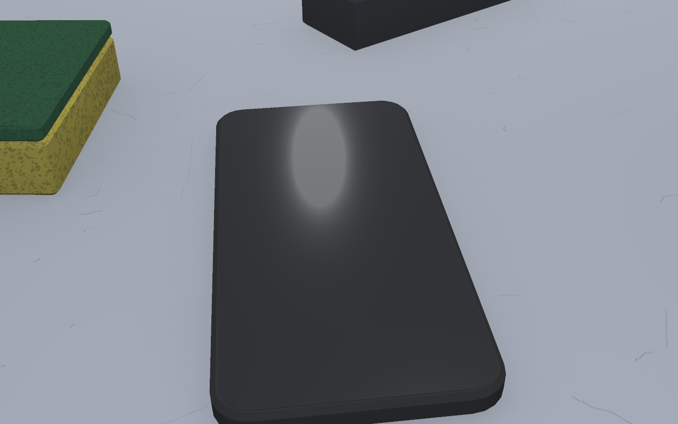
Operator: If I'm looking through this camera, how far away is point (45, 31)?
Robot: ~31.8 cm
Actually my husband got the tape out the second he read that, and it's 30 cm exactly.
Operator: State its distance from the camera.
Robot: 30 cm
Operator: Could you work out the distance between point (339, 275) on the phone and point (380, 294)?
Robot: ~1.3 cm
